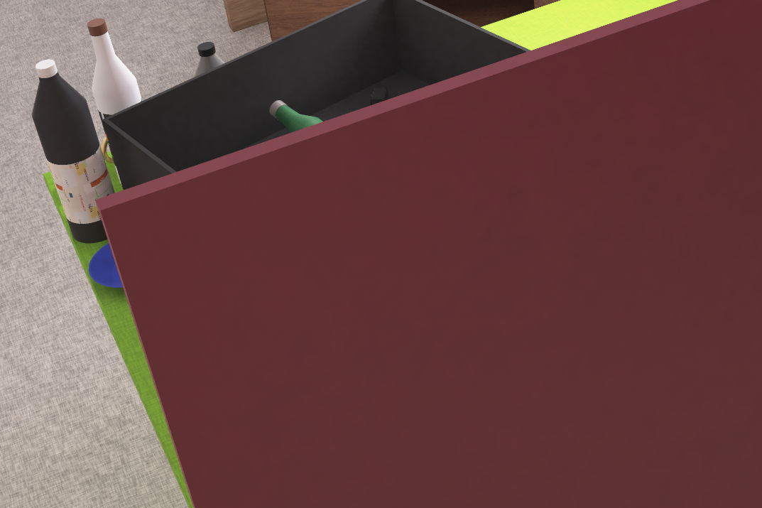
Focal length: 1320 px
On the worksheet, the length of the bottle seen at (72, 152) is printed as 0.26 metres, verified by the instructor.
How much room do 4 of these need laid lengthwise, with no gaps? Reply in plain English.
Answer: Going by the figure you gave, it's 1.04 metres.
